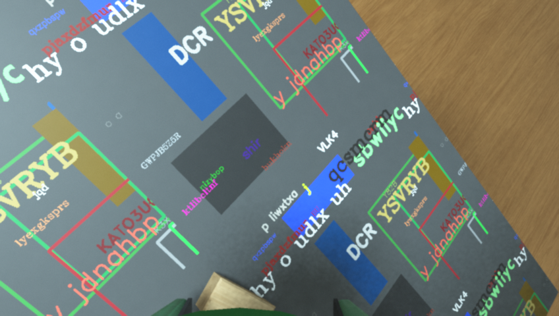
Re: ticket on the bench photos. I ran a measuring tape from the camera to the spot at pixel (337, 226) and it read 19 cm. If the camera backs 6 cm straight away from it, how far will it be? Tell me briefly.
Going by the figure you gave, it's 25 cm.
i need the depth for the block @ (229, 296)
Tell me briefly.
That's 15.3 cm.
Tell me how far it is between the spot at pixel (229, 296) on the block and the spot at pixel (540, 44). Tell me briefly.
It comes to 163.9 cm.
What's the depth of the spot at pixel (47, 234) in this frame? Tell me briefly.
That's 13.9 cm.
